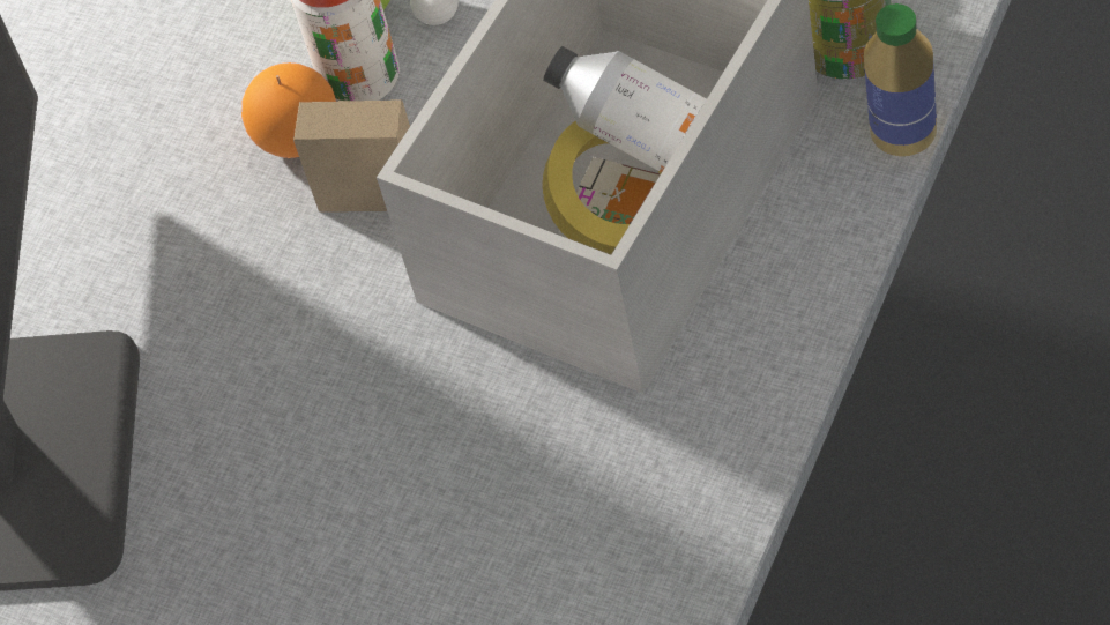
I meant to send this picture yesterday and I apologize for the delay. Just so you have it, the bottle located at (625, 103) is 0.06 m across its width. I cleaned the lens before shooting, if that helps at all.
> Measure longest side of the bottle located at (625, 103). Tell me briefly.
0.11 m end to end.
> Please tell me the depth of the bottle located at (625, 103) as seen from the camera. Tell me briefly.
2.1 m.
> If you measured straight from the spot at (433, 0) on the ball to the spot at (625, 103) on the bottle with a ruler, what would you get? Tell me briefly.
0.27 m
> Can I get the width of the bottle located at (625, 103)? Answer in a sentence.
It's 0.06 m, as stated.
